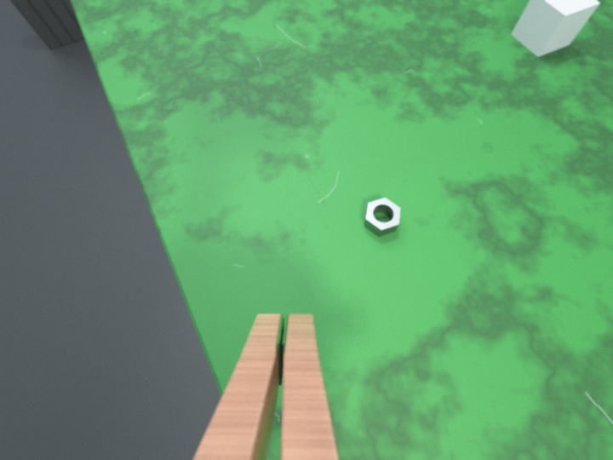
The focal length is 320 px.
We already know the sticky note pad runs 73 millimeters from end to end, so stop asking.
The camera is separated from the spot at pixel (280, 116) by 239 millimeters.
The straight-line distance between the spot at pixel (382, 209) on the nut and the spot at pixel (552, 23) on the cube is 202 millimeters.
